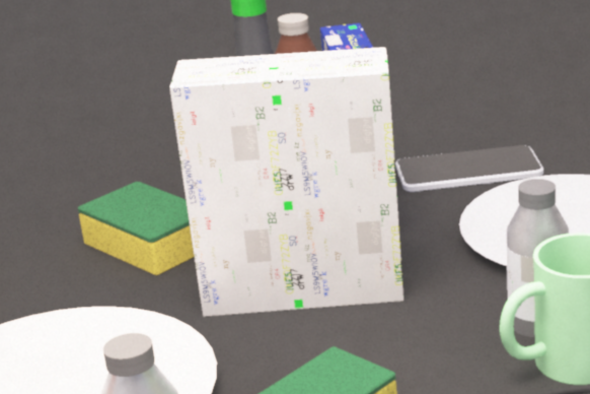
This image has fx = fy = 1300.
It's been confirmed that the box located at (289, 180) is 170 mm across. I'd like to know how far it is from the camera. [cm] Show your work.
Real size ≈ 17.0 cm (as stated)
Edge pixels: (185, 189), (394, 173)
Size in the image = √((394 - 185)² + (189 - 173)²) = 210 px
Distance from the camera = focal length × real size / size in the image = 1300 × 17.0 / 210 = 105.2 cm
